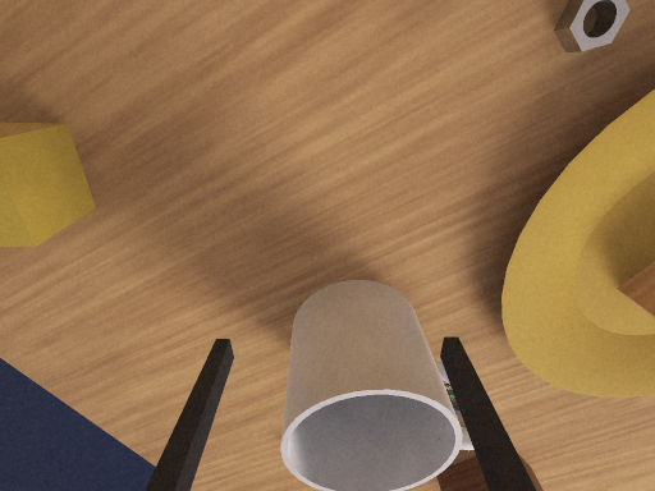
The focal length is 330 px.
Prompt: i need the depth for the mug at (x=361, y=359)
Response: roughly 14.1 cm

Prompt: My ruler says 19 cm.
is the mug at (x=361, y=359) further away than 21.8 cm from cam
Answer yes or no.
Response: no

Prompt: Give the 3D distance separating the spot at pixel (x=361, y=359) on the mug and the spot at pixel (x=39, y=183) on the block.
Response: roughly 20.5 cm

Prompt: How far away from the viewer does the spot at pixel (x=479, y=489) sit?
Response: roughly 35.9 cm

